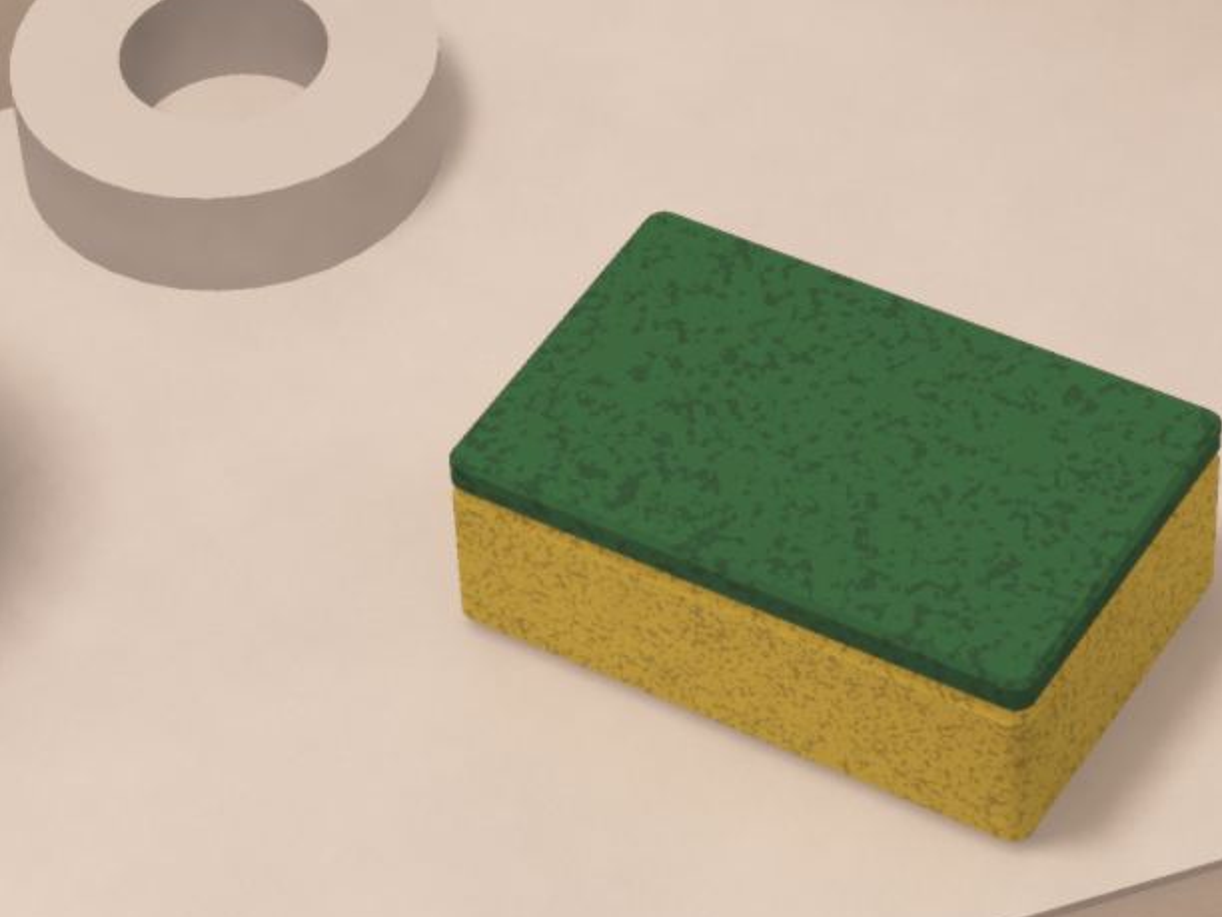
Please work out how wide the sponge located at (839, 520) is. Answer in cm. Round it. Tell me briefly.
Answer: 6 cm, roughly.
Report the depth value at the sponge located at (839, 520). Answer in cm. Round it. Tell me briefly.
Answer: I'd estimate 74 cm.
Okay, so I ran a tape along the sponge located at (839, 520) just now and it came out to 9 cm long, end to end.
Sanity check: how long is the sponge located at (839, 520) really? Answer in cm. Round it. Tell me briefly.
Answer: It's 9 cm long.
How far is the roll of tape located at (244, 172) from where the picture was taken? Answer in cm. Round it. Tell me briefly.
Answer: That's 78 cm.
